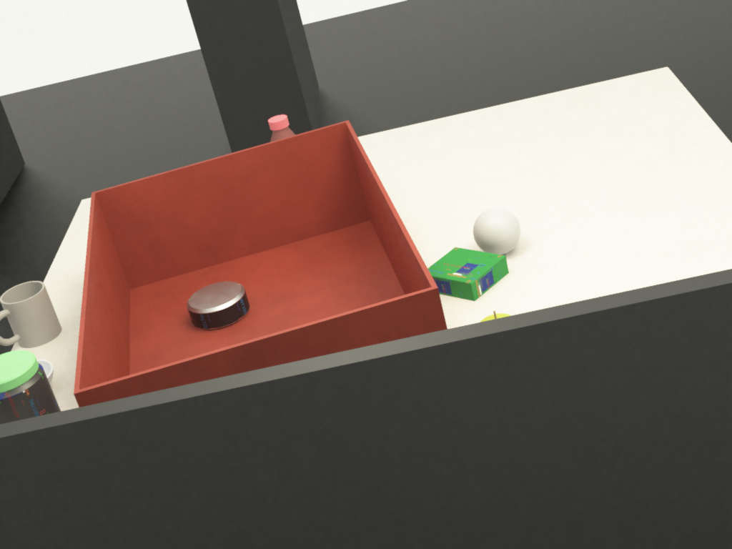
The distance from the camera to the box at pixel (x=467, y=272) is 161.1 centimetres.
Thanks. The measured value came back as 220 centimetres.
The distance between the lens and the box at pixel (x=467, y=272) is 220 centimetres.
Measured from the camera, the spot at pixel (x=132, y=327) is 239.6 centimetres away.
